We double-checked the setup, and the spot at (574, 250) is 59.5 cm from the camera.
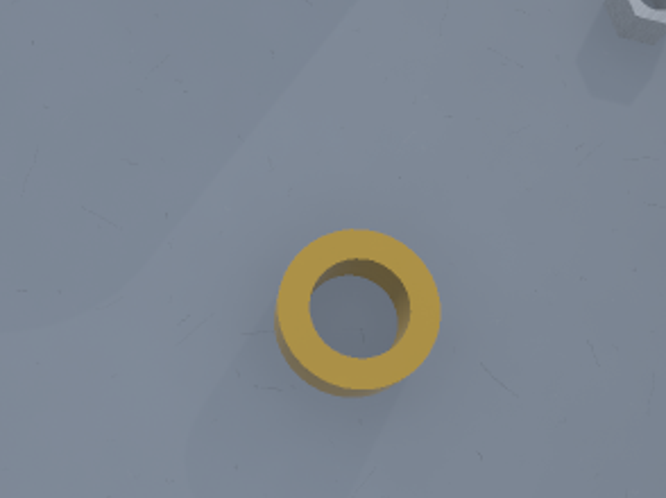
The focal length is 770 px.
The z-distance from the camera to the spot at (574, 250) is 59.5 cm.
